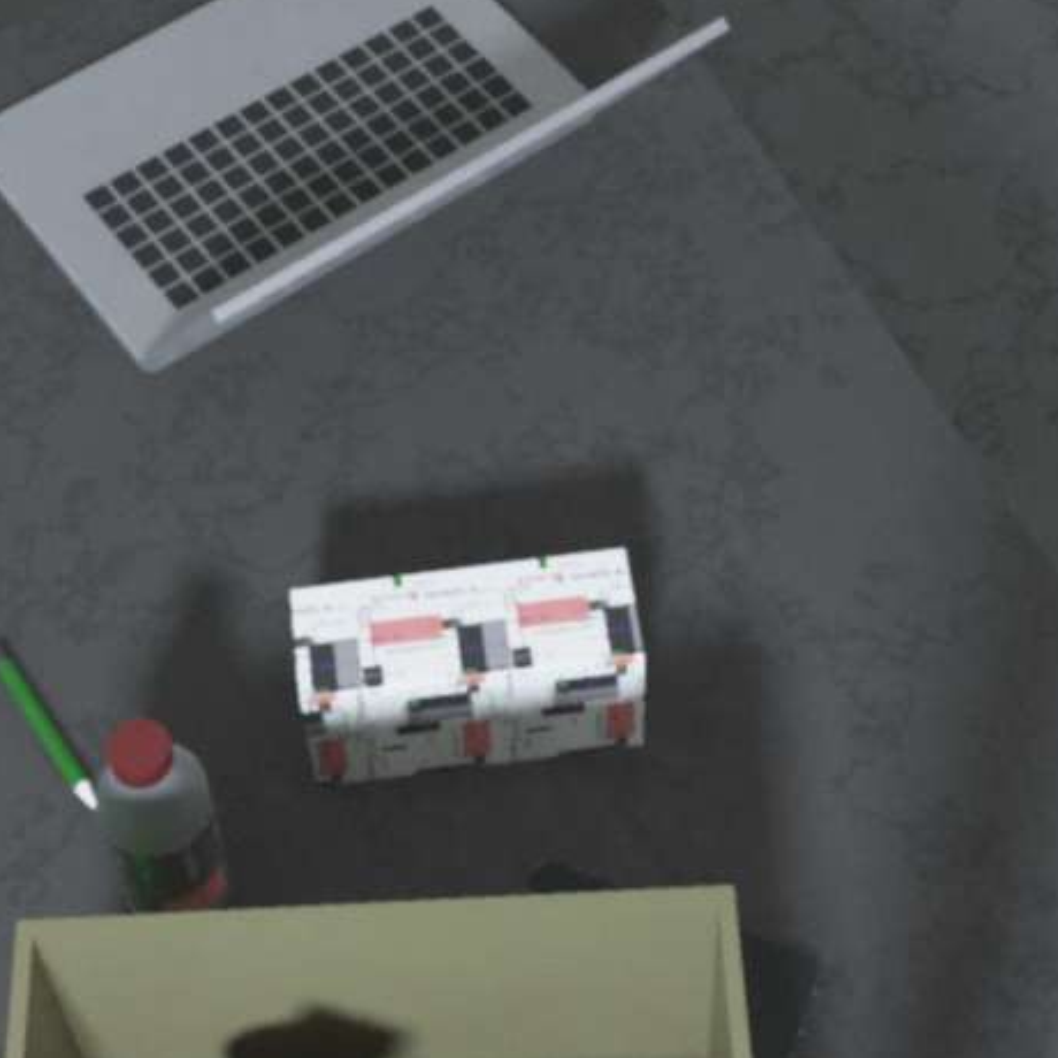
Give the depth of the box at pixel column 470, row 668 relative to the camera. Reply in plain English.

The camera is 4.3 ft from the box at pixel column 470, row 668.

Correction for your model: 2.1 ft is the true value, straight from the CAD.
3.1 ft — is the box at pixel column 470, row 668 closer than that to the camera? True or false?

true

